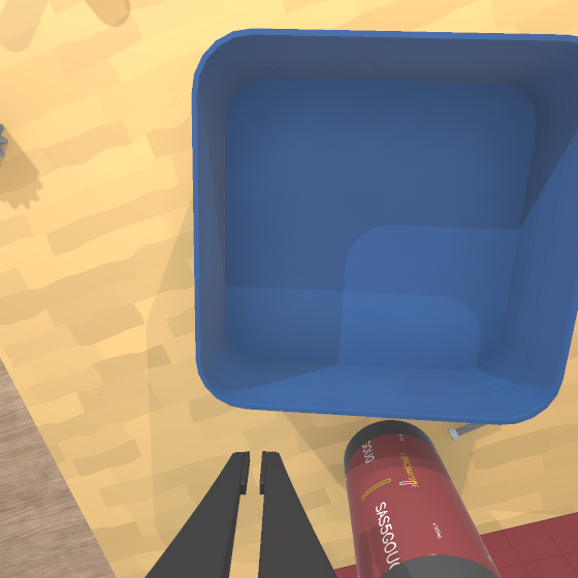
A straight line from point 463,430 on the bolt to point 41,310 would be 0.27 m long.
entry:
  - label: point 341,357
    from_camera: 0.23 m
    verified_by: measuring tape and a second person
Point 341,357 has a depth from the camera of 0.23 m.
